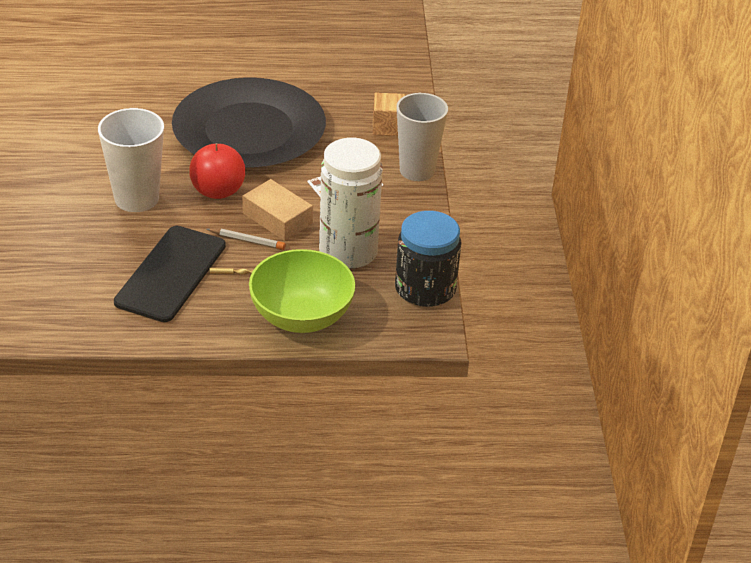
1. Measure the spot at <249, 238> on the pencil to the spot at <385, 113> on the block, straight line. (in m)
The distance is about 0.29 m.
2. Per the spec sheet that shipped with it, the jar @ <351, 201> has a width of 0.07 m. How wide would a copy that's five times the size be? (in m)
Going by the figure you gave, it's 0.35 m.
